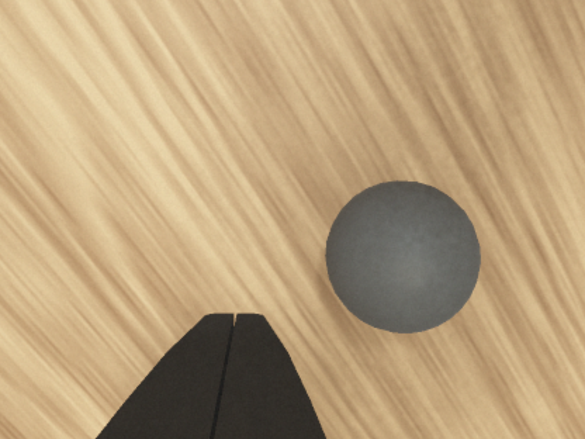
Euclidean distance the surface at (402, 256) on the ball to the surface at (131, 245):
8.2 cm
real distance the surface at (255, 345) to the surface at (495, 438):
12.4 cm
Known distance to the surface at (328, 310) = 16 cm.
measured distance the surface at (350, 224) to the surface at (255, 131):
4.1 cm
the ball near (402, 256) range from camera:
11.3 cm
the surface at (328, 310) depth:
16 cm
